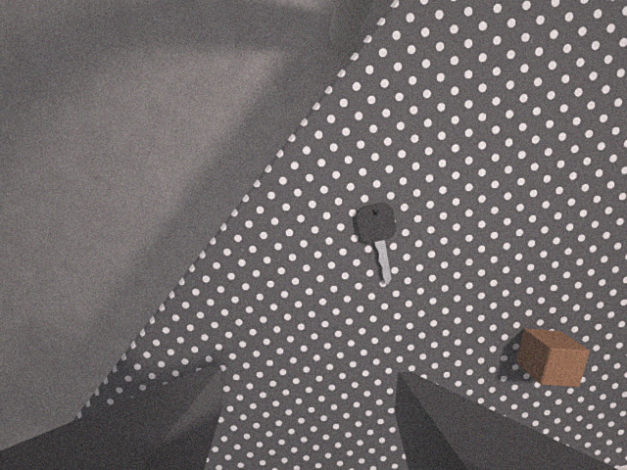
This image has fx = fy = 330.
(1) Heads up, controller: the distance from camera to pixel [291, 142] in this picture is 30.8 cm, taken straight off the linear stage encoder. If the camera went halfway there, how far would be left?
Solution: 15.4 cm.
